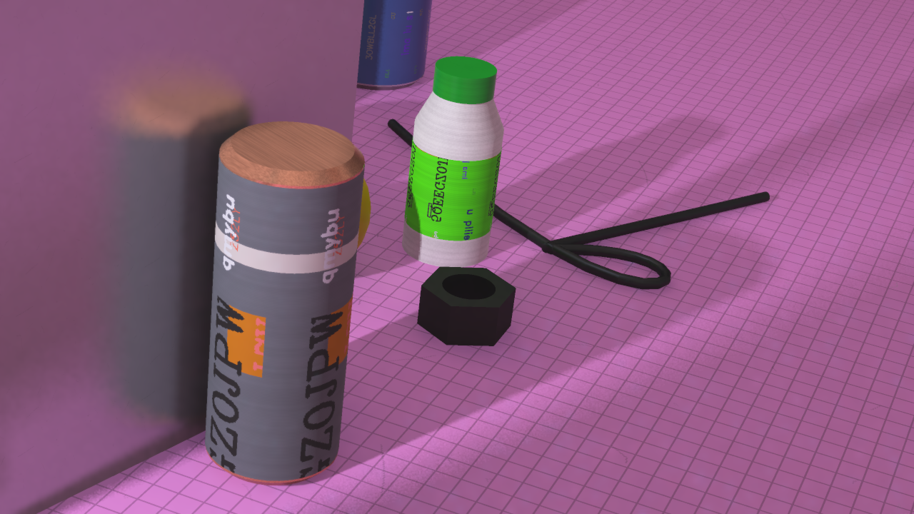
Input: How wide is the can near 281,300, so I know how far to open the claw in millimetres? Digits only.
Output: 52
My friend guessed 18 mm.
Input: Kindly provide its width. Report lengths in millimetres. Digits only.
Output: 52
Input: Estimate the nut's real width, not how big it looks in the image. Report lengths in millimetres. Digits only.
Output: 43
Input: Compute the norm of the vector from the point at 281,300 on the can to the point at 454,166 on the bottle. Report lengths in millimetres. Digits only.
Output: 216
